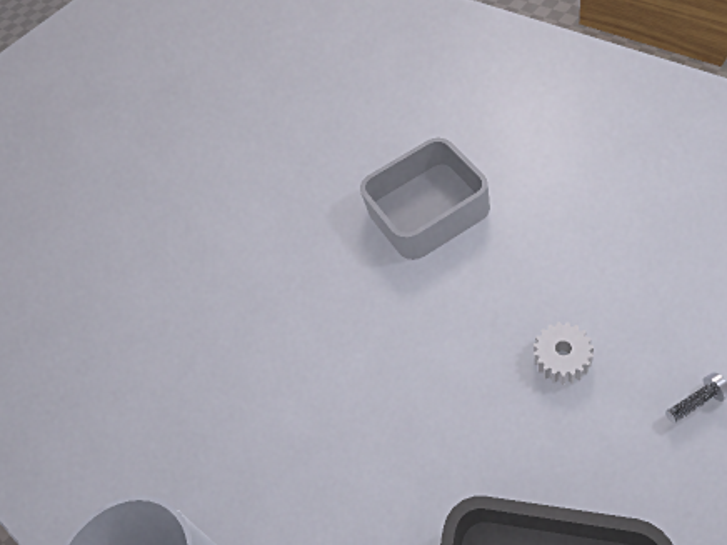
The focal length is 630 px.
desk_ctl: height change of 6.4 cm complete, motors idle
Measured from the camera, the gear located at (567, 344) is 44.2 cm away.
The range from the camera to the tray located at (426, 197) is 55.9 cm.
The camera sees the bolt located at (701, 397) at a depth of 39.9 cm.
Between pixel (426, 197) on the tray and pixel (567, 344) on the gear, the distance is 19 cm.
